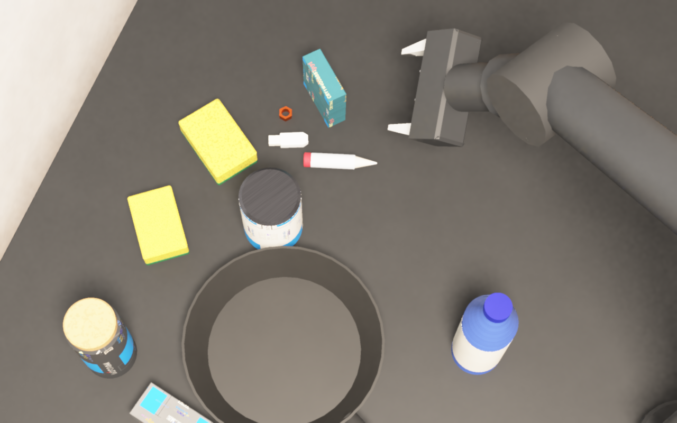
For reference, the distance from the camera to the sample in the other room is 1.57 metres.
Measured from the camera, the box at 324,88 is 1.46 metres away.
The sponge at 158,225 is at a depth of 1.45 metres.
